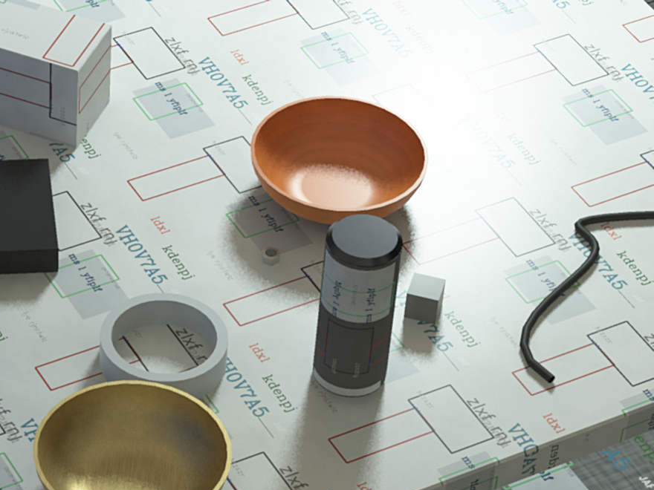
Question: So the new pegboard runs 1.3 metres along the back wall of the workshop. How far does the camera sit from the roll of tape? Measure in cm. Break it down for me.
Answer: Real size ≈ 9.2 cm
Endpoints: (100, 329), (226, 354)
Size in the image = √((226 − 100)² + (354 − 329)²) = 128 px
Focal length ≈ 2890 px
Distance = focal length × real size / size in the image = 2890 × 9.2 / 128 = 207.7 cm
